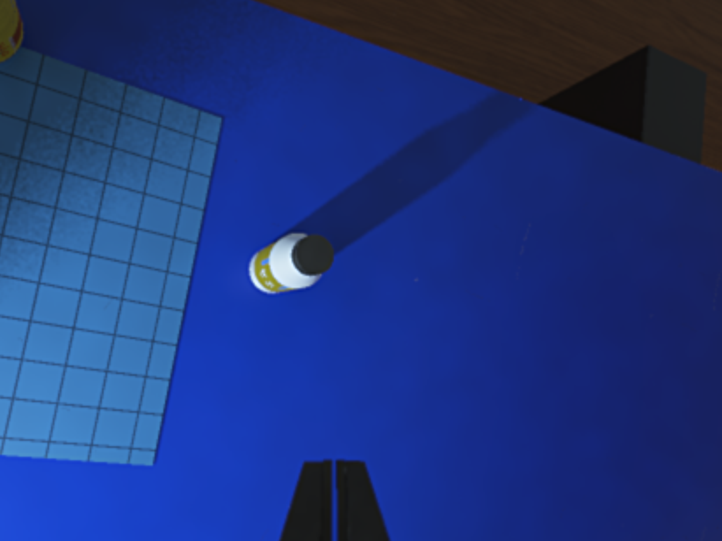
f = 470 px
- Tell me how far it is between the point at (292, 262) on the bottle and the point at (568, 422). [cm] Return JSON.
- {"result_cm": 45.9}
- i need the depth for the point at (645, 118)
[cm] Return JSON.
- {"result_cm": 130.2}
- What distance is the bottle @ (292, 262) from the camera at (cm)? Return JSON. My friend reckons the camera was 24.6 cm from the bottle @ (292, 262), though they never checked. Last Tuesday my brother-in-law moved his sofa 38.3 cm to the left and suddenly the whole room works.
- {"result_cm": 35.6}
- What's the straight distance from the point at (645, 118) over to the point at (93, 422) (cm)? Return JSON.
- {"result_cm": 141.5}
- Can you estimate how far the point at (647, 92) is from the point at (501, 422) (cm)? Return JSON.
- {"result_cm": 112}
